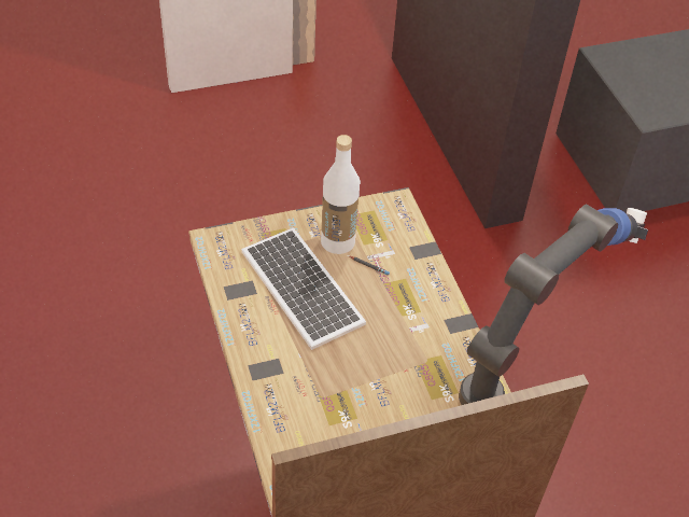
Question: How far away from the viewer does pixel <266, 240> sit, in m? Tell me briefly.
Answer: Close to 2.21 m.

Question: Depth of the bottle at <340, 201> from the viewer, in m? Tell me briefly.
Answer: I'd say 2.09 m.

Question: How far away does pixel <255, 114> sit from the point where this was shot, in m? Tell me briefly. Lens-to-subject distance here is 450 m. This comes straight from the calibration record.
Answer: Roughly 3.56 m. The 450 m figure must have the wrong number or unit.

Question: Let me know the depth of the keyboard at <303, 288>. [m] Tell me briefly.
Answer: The keyboard at <303, 288> sits about 2.13 m away.

